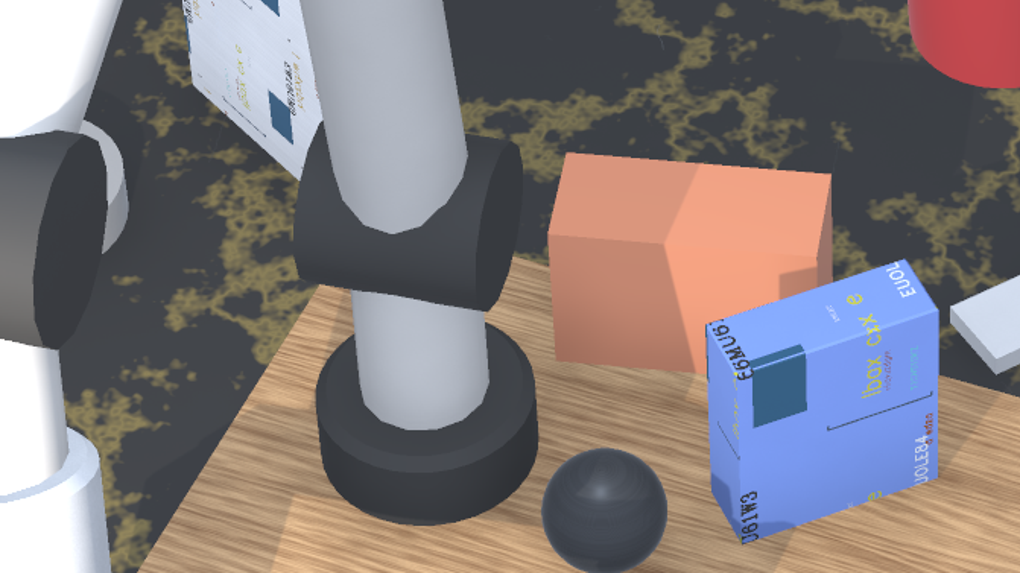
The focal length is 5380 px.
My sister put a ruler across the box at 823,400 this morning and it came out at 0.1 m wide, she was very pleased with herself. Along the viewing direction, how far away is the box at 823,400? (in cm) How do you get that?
Real size ≈ 10.0 cm (as stated)
Edge pixels: (710, 439), (936, 363)
Apparent size = √((936 - 710)² + (439 - 363)²) = 238 px
Depth = focal length × real size / apparent size = 5380 × 10.0 / 238 = 226.1 cm
